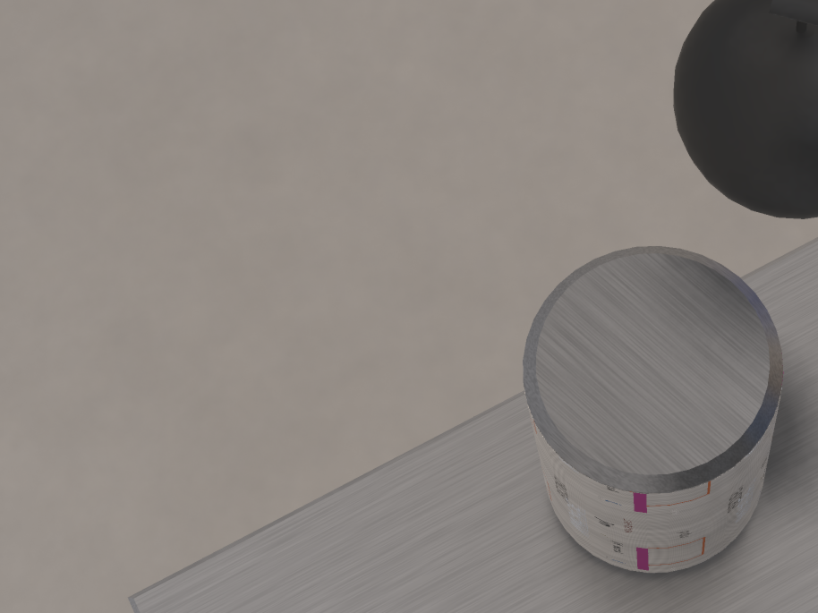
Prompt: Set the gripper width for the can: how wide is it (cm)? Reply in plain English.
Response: I'd say 7.1cm.

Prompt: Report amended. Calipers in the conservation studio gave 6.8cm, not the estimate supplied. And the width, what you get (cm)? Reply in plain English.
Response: 6.8cm wide.

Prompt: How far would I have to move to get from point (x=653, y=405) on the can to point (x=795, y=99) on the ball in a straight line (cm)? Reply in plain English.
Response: It comes to 9.7cm.

